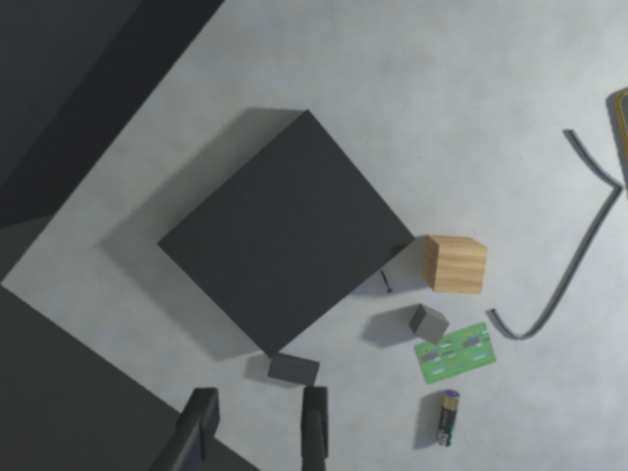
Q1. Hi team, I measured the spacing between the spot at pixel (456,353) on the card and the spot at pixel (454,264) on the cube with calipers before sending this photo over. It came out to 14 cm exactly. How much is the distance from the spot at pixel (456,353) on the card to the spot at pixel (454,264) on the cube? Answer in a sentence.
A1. It comes to 14 cm.

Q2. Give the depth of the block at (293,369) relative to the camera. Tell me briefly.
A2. 50.6 cm from the camera.

